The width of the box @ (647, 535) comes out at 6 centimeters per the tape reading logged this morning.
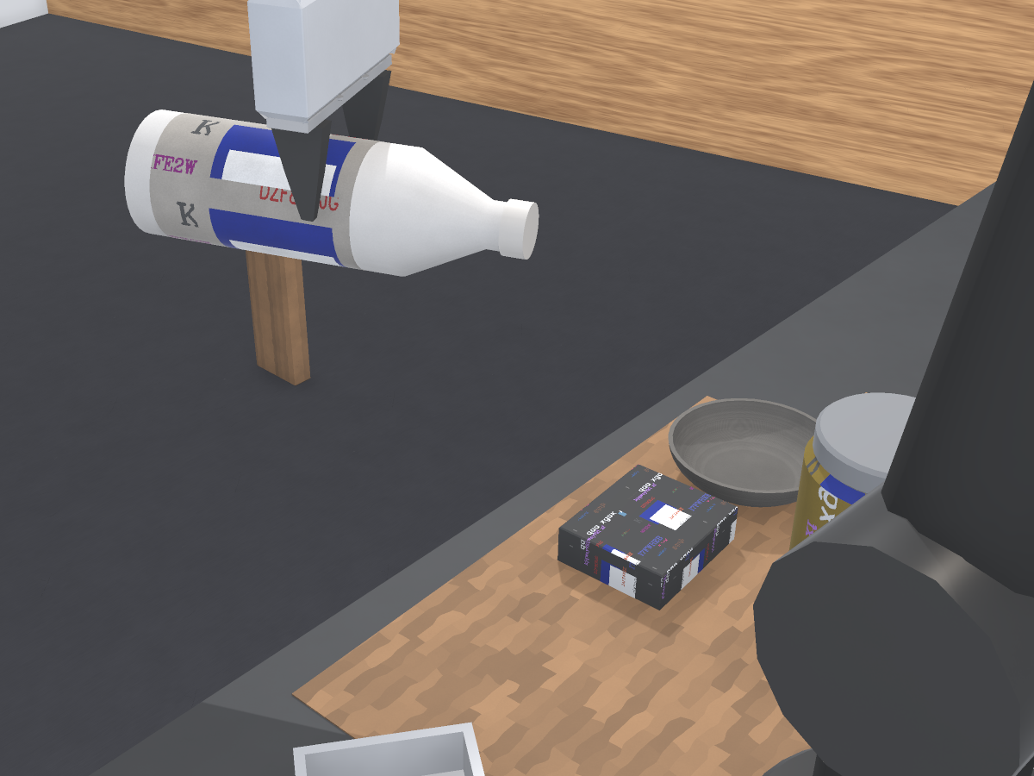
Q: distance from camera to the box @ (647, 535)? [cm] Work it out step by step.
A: Actual size = 6.0 cm (given)
Endpoints: (588, 504), (708, 563)
Size in the image = sqrt((708 - 588)^2 + (563 - 504)^2) = 134 px
Focal length ≈ 1310 px
Depth = focal length * actual size / size in the image = 1310 * 6.0 / 134 = 58.7 cm
